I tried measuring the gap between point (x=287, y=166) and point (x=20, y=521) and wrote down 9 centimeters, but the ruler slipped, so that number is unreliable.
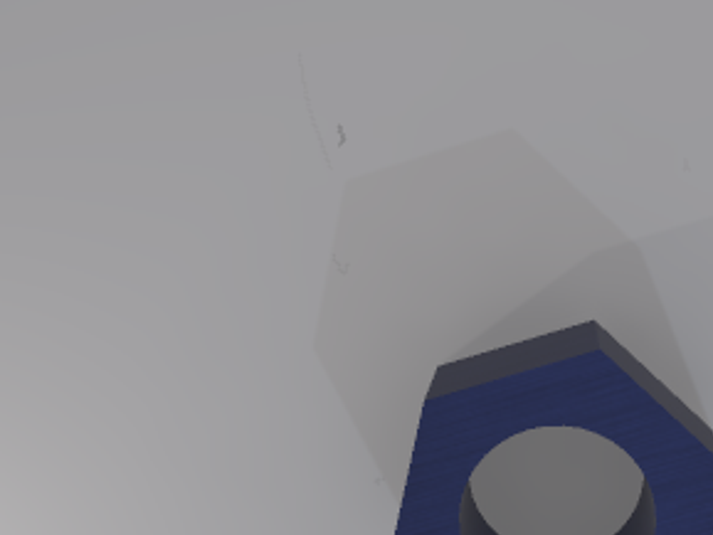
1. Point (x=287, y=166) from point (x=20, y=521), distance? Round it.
6 centimeters
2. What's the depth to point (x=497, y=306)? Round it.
17 centimeters
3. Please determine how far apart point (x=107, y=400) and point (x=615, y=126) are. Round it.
8 centimeters
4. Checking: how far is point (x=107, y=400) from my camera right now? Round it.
18 centimeters
